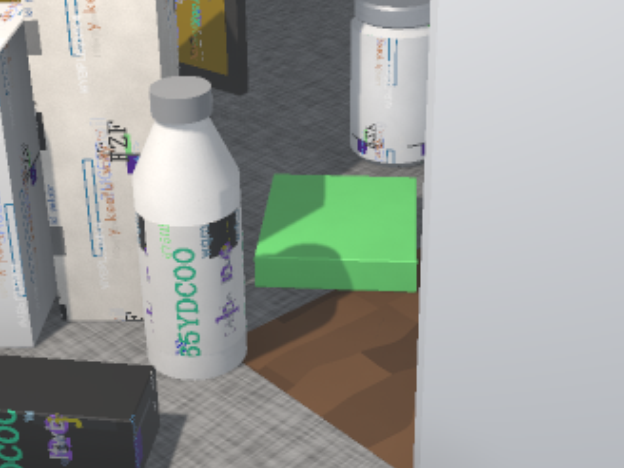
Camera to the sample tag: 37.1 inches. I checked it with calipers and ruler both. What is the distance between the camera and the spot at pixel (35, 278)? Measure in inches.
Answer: 25.5 inches.
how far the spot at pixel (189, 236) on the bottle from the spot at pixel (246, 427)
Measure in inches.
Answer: 3.8 inches.
